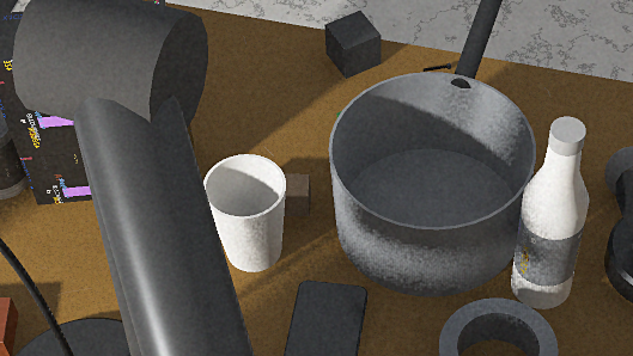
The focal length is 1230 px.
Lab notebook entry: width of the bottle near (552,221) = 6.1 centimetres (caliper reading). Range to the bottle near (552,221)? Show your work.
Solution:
Physical span = 6.1 cm (given)
Opposite edges: (522, 208), (586, 217)
Span in pixels = √((586 - 522)² + (217 - 208)²) = 65 px
Distance = focal length · physical span / span in pixels = 1230 · 6.1 / 65 = 115.4 cm
